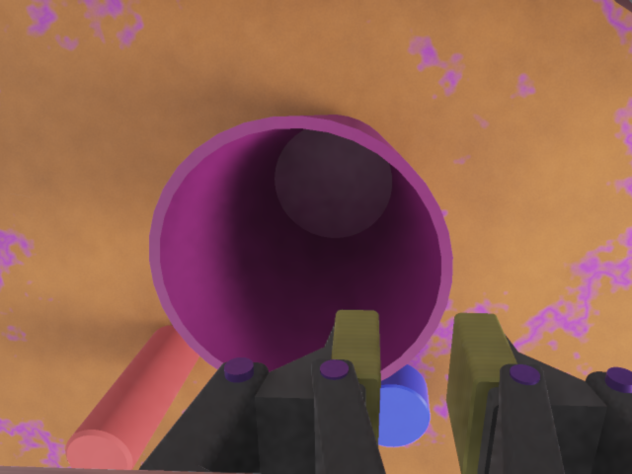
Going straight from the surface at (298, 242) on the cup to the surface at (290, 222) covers 1.2 centimetres.
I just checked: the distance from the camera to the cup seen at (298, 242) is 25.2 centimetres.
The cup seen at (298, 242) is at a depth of 25.2 centimetres.
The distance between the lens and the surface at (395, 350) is 16.8 centimetres.
